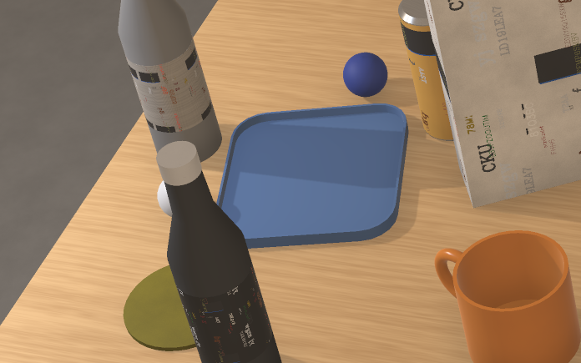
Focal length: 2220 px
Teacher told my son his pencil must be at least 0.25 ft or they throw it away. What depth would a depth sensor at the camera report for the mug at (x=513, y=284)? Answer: 5.7 ft
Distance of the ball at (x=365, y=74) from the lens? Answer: 6.4 ft
